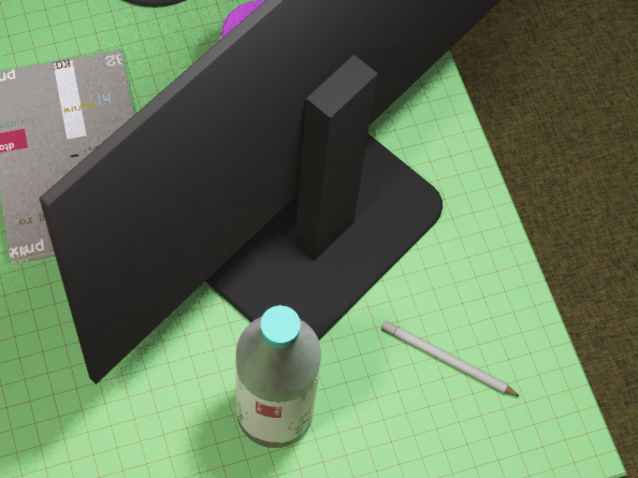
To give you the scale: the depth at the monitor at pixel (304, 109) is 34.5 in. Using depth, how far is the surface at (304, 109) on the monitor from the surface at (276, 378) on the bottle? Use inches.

6.5 in

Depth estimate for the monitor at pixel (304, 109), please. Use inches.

34.5 in

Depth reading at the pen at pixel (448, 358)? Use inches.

40.2 in

